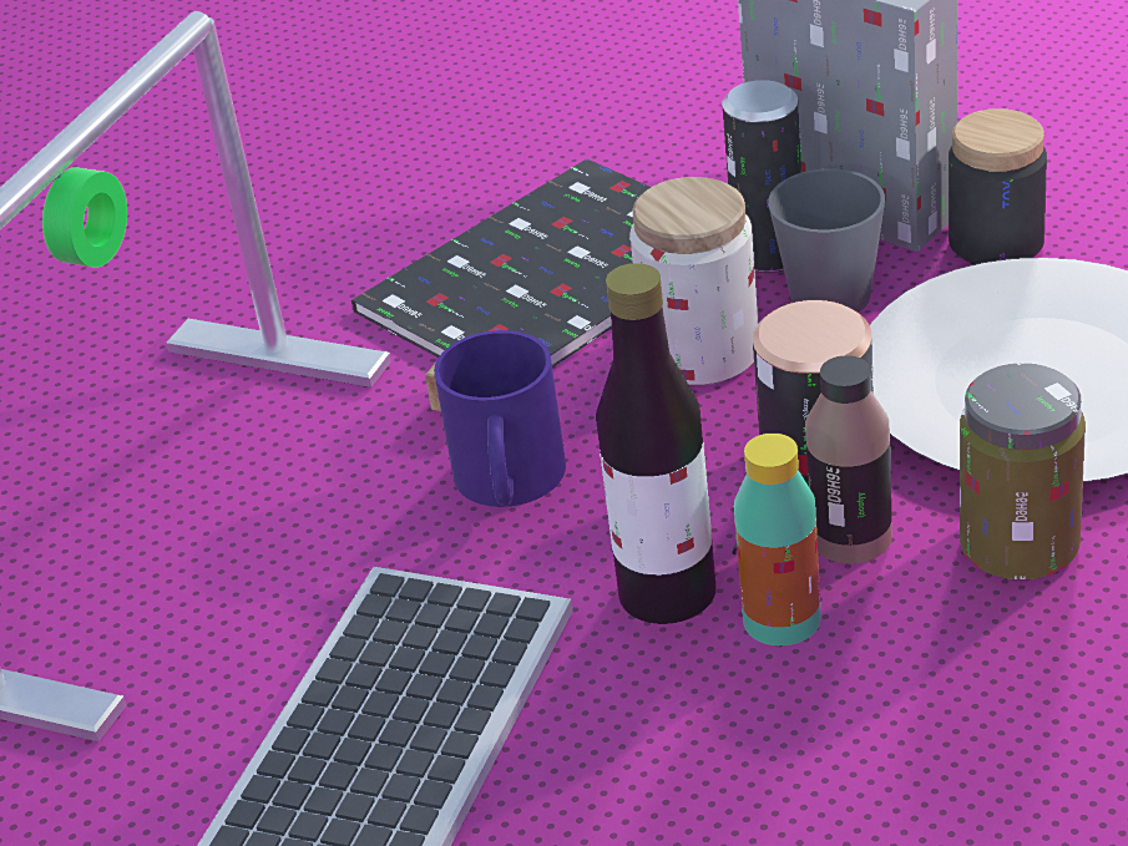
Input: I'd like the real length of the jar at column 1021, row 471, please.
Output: 13 centimeters.
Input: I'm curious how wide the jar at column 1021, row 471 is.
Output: 7 centimeters.
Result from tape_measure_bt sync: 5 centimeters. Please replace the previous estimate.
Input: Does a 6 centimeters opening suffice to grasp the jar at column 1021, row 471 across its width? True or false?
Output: True.
